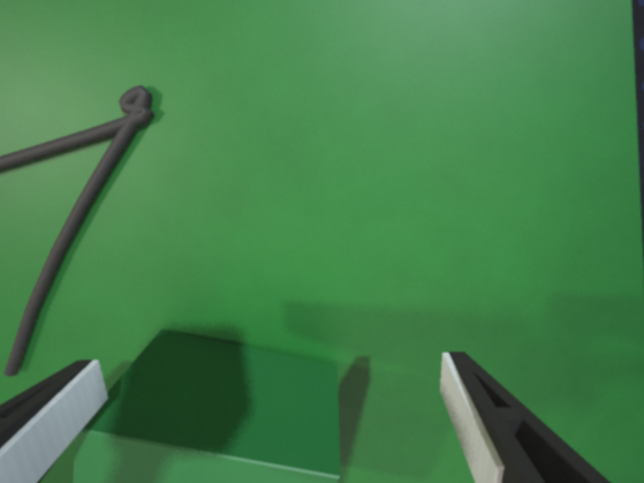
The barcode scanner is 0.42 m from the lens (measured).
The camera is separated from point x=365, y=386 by 0.169 m.
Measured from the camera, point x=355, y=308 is 0.157 m away.
